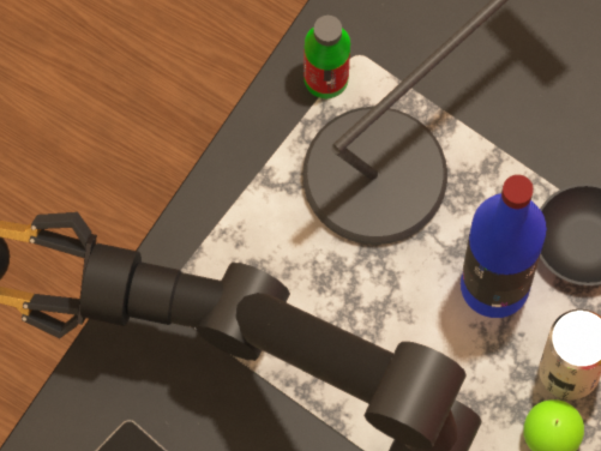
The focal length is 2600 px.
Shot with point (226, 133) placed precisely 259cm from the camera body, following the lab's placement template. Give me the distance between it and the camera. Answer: 259cm
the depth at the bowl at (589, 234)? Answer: about 255cm
